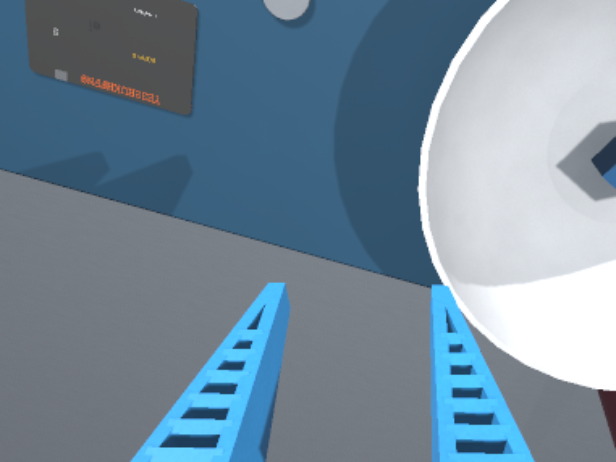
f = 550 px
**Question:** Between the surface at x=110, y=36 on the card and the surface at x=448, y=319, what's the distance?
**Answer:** 25.4 centimetres

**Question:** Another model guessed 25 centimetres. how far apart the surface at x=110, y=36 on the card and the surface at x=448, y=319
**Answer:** 25.4 centimetres

